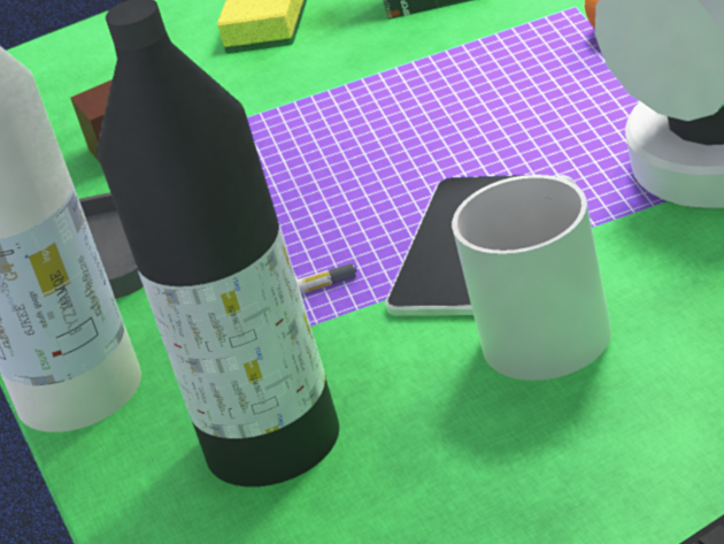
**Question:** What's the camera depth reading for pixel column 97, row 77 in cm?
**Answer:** Pixel column 97, row 77 has a depth from the camera of 174.5cm.

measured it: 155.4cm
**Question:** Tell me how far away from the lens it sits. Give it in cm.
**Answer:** The distance between the lens and pixel column 97, row 77 is 155.4cm.

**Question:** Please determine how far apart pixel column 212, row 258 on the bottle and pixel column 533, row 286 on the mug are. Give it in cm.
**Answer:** The segment joining pixel column 212, row 258 on the bottle and pixel column 533, row 286 on the mug has a length of 18.3cm.

